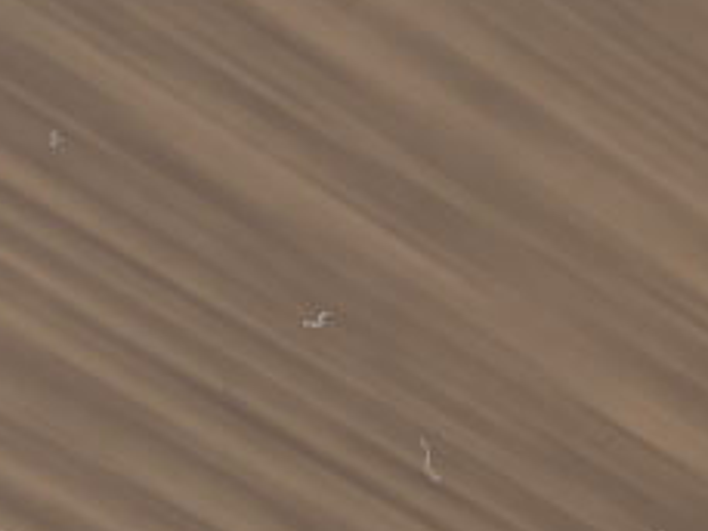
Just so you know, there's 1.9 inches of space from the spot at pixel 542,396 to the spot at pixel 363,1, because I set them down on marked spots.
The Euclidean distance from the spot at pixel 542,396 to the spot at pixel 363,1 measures 1.9 inches.
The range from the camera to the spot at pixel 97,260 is 6.2 inches.
